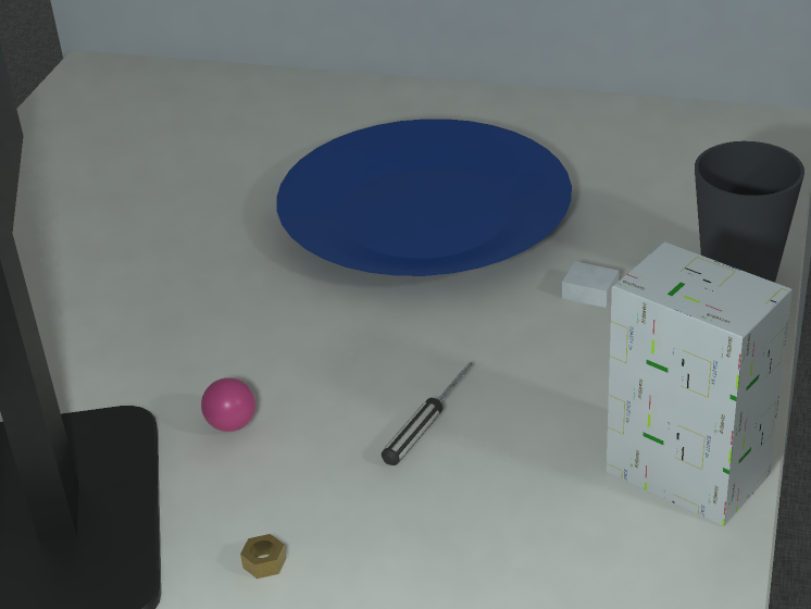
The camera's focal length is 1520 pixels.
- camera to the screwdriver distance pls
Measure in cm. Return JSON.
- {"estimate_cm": 110}
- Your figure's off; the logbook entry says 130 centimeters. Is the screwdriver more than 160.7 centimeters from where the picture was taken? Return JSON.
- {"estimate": false}
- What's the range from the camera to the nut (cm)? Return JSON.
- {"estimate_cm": 120.4}
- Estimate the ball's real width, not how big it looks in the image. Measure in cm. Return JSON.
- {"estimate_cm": 4.5}
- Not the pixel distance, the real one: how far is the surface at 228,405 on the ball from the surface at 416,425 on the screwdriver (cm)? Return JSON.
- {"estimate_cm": 16.1}
